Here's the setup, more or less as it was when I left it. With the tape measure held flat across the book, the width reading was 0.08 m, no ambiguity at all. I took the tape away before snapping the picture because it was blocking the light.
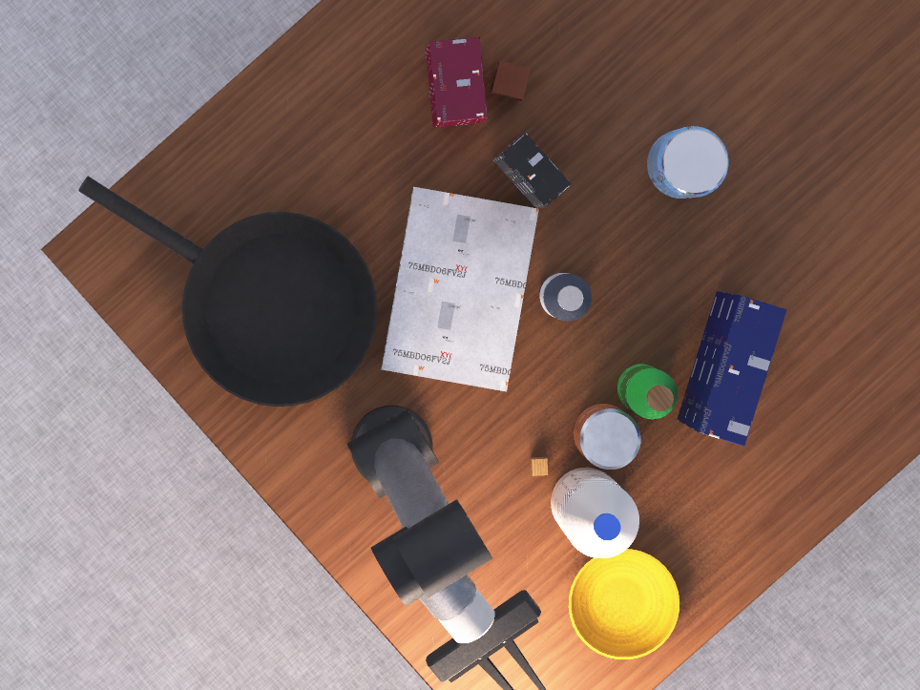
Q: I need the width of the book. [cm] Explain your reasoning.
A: Physical size = 8.0 cm (your figure)
No estimate is needed, so the answer is 8.0 cm.
